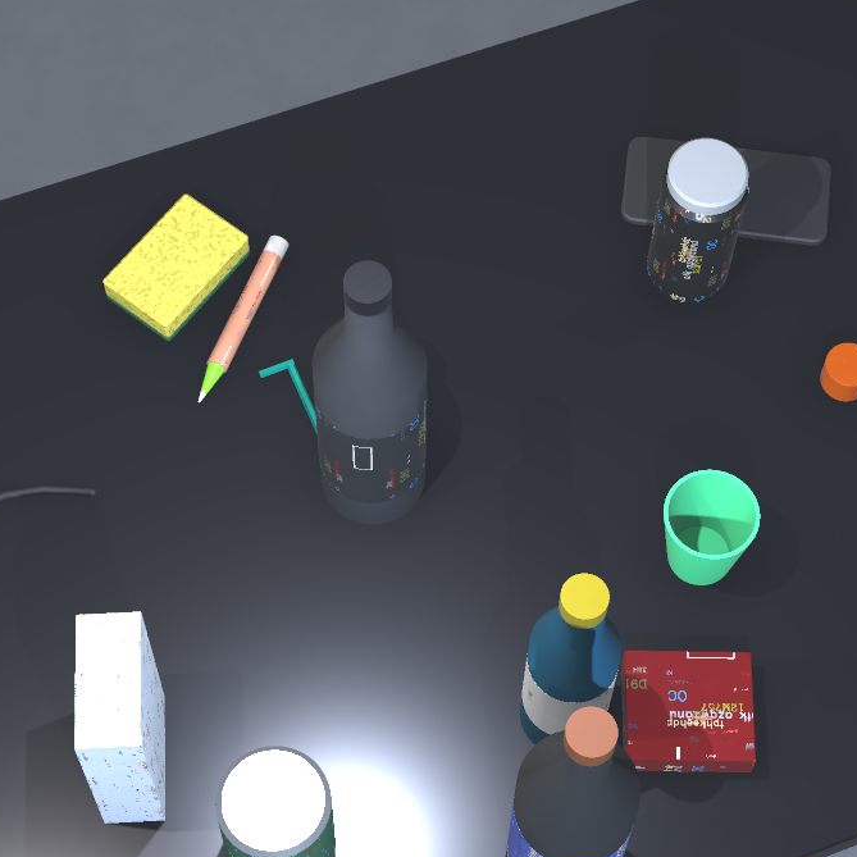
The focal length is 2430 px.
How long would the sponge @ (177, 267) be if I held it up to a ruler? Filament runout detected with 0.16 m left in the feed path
Roughly 0.1 m at its longest.
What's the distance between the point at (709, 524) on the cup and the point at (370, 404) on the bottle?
0.3 m
